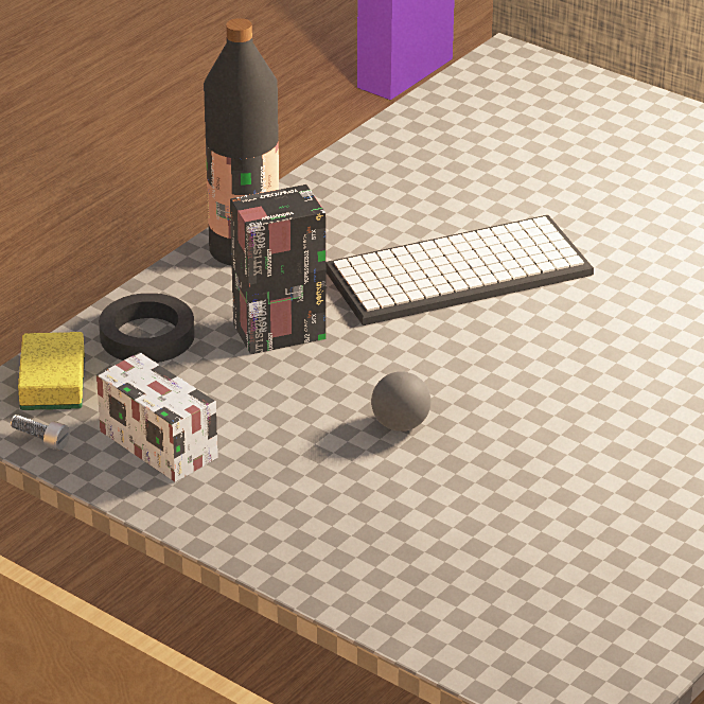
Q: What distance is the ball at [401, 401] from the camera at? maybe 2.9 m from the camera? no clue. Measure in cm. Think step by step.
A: True span ~ 6.6 cm
Edge pixels: (379, 422), (421, 380)
Span in pixels = sqrt((421 - 379)**2 + (422 - 380)**2) = 59 px
Focal length ~ 2520 px
Depth = focal length * true span / span in pixels = 2520 * 6.6 / 59 = 281.9 cm
